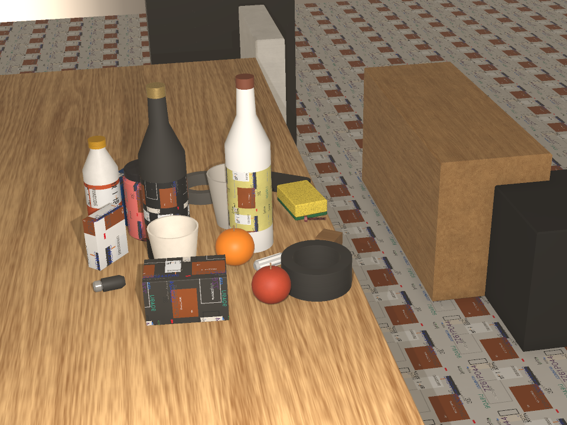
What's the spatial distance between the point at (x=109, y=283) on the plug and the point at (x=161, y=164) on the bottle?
0.21 m

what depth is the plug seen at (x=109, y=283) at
1.43 m

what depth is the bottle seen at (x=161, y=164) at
1.43 m

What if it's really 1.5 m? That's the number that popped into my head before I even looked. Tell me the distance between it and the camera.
1.43 m

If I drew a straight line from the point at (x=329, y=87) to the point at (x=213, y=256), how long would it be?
3.2 m

